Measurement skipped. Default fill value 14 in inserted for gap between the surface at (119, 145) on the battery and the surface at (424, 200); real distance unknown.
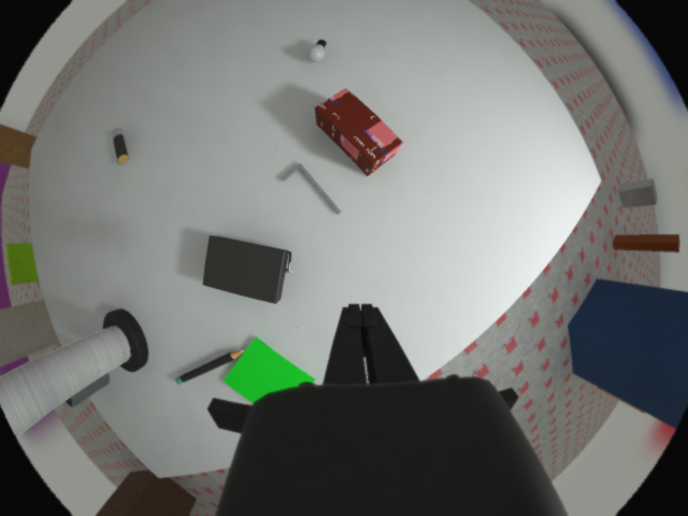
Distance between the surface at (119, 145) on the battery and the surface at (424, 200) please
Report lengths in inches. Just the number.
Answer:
16
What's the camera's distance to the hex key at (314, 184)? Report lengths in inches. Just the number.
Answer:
8.5
